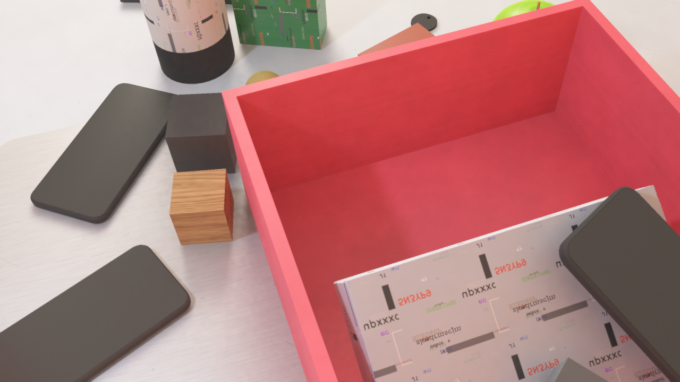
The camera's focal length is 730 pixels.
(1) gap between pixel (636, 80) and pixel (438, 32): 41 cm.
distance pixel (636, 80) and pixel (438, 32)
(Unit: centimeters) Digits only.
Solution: 41
